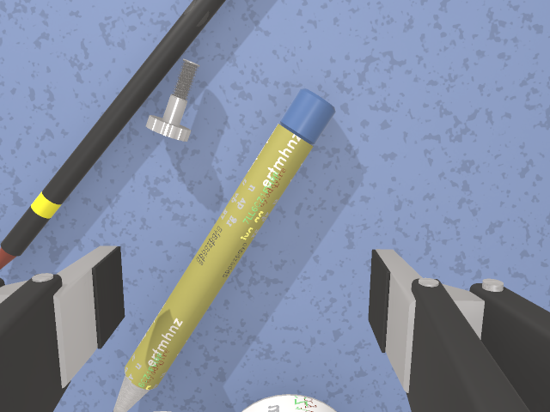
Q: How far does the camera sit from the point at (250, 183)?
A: 6.1 inches
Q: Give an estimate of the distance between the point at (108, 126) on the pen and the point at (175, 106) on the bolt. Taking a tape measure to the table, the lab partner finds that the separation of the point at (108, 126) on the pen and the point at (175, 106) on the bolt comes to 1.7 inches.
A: 1.7 inches
